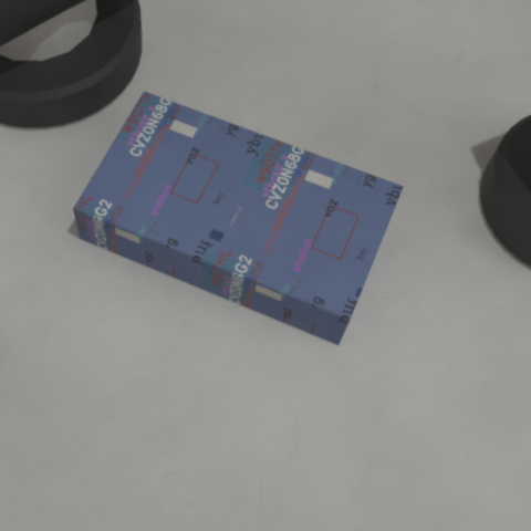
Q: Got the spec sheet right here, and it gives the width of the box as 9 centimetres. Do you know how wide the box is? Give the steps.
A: Physical size ≈ 9.0 cm (given)
So the width is 9.0 cm.
